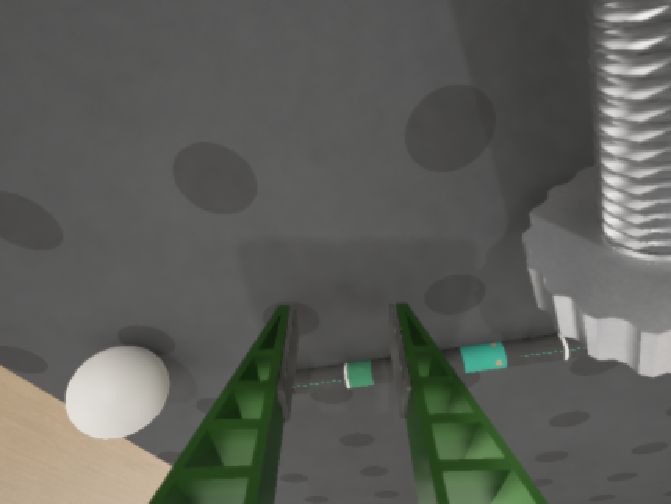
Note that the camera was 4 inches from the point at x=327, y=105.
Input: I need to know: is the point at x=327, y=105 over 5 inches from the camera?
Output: No.
